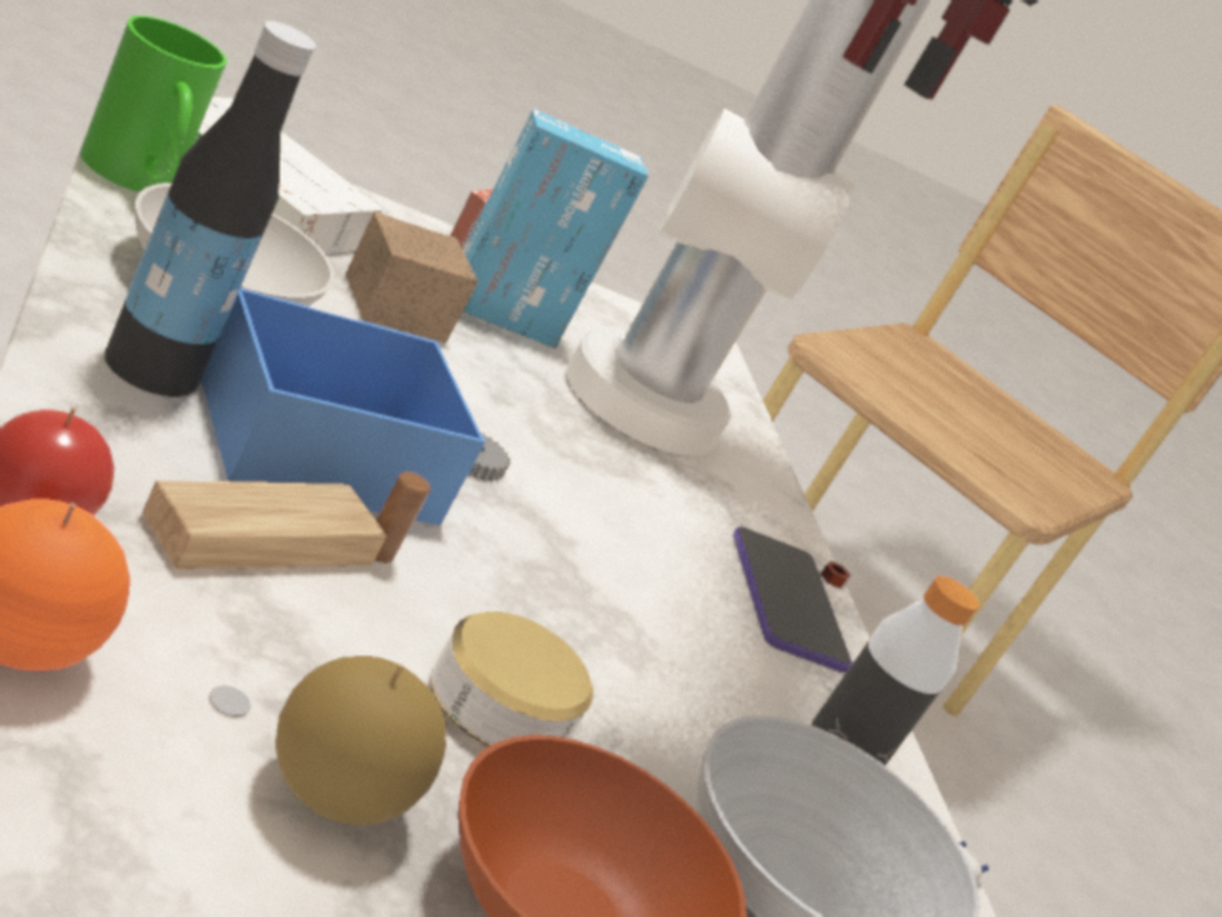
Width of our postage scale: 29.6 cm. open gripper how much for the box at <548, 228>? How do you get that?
Depth: about 128.7 cm
Endpoints: (488, 202), (602, 260)
Span in the image = sqrt((602 - 488)^2 + (260 - 202)^2) = 128 px
Focal length: about 1620 px
Actual span = depth * span in the image / focal length = 128.7 * 128 / 1620 = 10.2 cm
